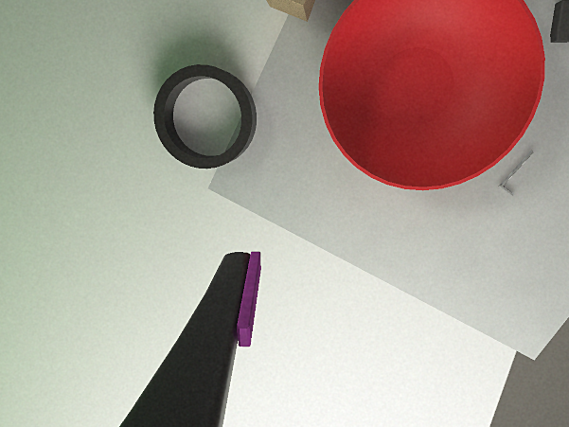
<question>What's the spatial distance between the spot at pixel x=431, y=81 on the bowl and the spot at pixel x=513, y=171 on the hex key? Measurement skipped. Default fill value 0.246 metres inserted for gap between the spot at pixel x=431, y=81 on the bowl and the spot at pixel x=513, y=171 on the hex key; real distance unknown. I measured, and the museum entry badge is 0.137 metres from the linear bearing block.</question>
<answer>0.116 metres</answer>
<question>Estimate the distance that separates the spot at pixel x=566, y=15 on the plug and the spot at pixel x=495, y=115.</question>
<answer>Roughly 0.098 metres.</answer>
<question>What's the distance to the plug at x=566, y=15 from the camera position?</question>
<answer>Depth: 0.345 metres.</answer>
